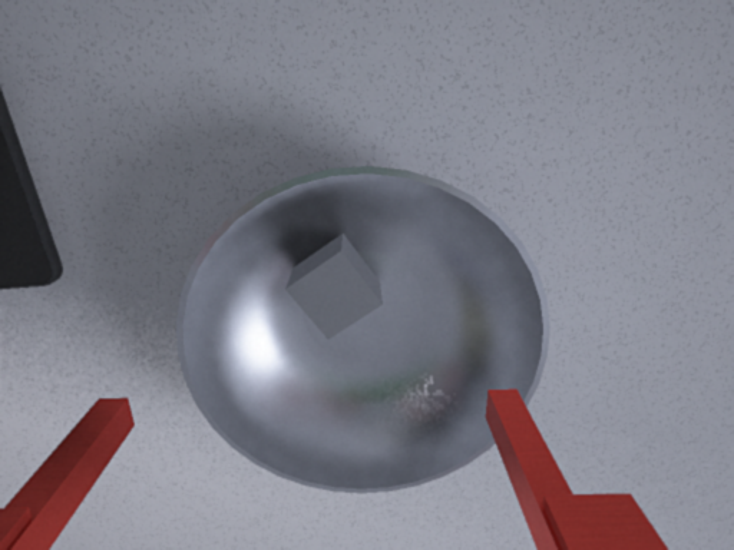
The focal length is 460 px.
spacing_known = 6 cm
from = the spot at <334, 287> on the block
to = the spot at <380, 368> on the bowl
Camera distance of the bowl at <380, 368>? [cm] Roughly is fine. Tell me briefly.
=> 21 cm.
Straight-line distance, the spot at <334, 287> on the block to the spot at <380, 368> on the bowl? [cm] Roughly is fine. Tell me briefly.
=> 6 cm, going by the figure you gave.
